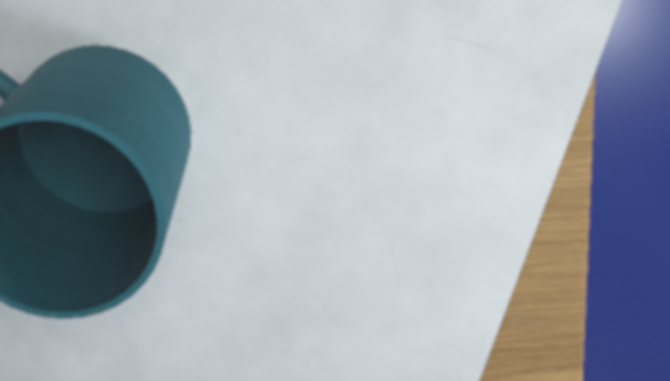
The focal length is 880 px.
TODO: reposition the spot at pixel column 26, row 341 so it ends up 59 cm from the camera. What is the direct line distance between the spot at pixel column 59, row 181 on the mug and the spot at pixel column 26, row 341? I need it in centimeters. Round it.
That's roughly 10 cm.
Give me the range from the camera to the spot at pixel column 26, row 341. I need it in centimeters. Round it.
Maybe 44 cm.
